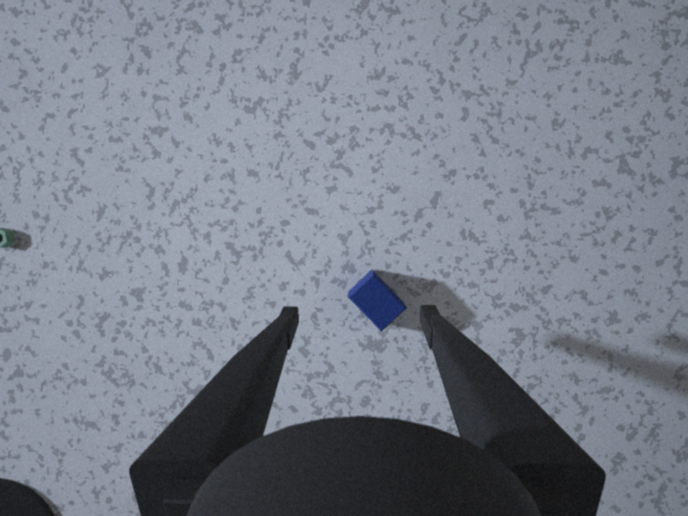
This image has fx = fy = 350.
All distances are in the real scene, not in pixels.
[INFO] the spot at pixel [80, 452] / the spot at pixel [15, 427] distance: 5 cm.
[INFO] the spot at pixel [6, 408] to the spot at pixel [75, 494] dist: 9 cm.
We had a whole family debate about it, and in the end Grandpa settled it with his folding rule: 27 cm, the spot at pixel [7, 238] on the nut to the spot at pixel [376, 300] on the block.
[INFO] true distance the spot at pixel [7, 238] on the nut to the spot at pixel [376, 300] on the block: 27 cm.
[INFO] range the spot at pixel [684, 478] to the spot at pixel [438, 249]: 24 cm.
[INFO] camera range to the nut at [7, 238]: 26 cm.
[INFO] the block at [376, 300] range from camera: 23 cm.
